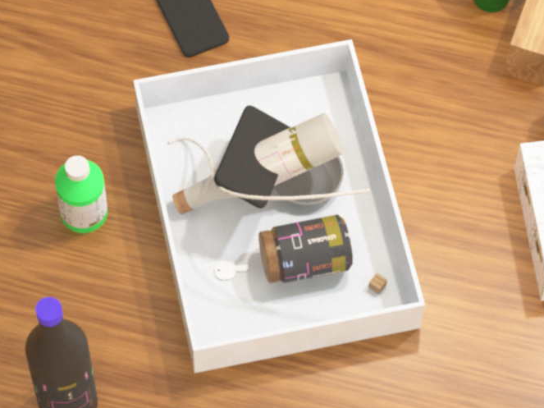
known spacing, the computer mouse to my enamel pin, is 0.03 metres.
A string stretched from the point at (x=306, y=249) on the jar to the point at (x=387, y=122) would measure 0.27 metres.
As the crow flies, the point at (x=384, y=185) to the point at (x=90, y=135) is 0.41 metres.
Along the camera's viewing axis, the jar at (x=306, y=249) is 2.67 metres out.
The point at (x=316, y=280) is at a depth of 2.73 metres.
